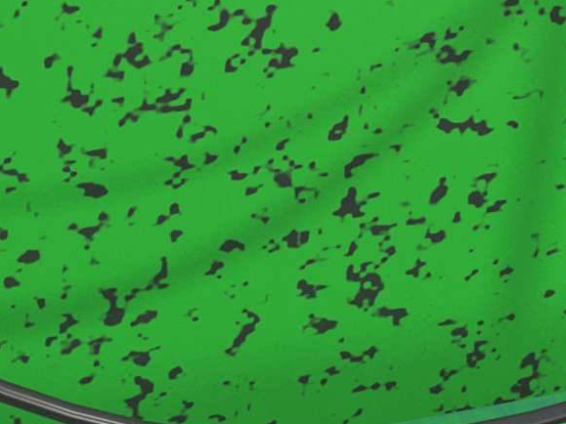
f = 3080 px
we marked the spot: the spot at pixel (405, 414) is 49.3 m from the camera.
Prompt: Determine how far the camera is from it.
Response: Roughly 49.3 inches. The 49.3 m figure must have the wrong number or unit.

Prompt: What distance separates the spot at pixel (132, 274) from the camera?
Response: Maybe 45.3 inches.

